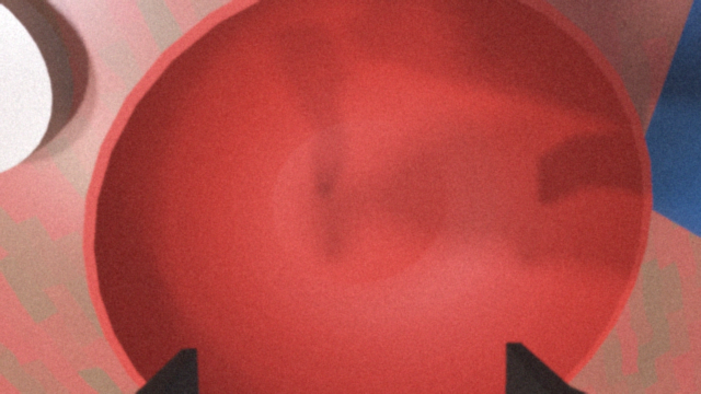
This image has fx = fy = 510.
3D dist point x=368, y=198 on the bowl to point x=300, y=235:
32 mm
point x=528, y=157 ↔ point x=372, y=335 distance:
102 mm
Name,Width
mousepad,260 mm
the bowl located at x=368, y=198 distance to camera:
209 mm
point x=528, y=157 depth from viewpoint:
195 mm
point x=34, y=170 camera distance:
192 mm
